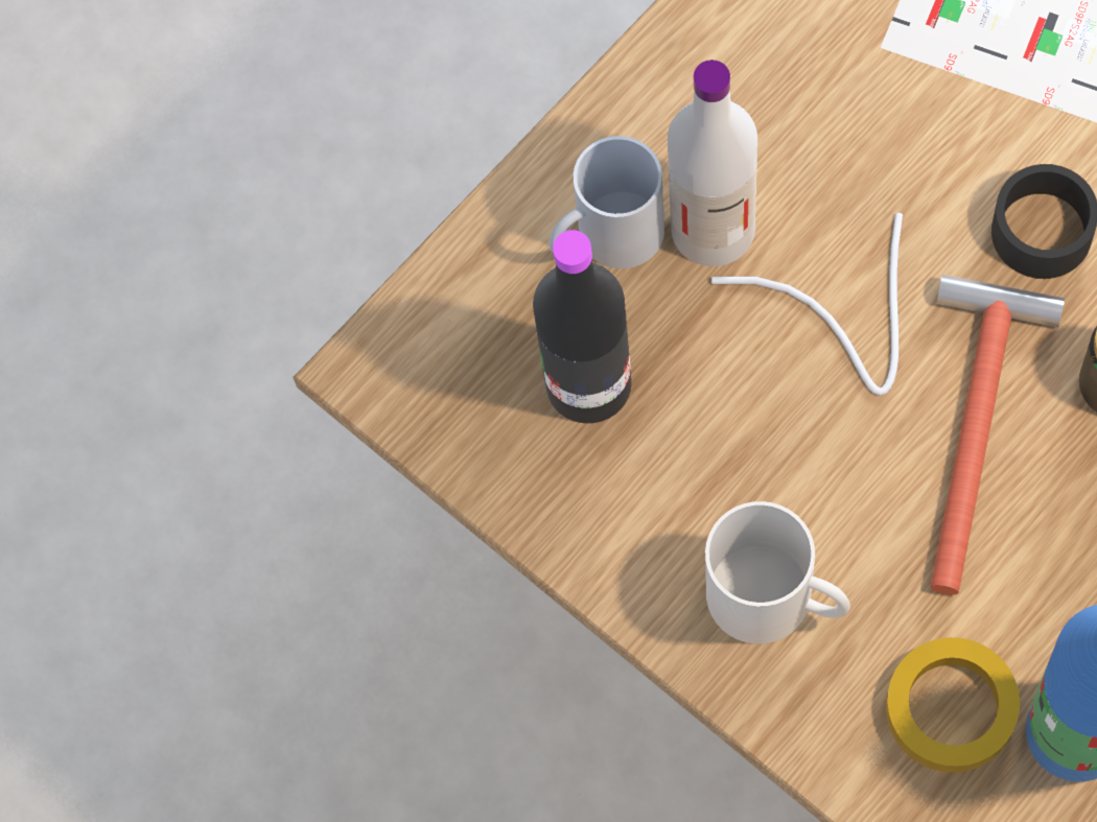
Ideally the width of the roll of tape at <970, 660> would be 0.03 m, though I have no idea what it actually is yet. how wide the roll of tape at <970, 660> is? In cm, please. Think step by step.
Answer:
Distance from the camera ≈ 244.6 cm
Edge pixels: (888, 692), (1017, 717)
Apparent size = √((1017 - 888)² + (717 - 692)²) = 131 px
Focal length ≈ 2910 px
Real size = distance from the camera · apparent size / focal length = 244.6 · 131 / 2910 = 11.0 cm
